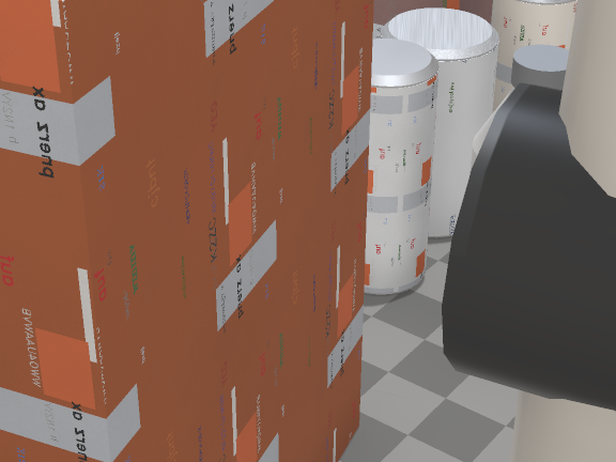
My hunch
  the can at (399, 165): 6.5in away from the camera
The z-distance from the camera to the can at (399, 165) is 25.8in.
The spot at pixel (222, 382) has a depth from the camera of 17.1in.
